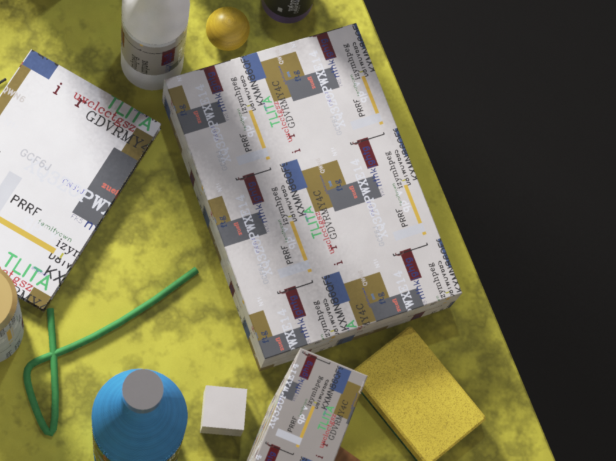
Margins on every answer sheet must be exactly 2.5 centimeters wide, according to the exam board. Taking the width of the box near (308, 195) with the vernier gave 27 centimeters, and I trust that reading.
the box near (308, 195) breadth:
27 centimeters.
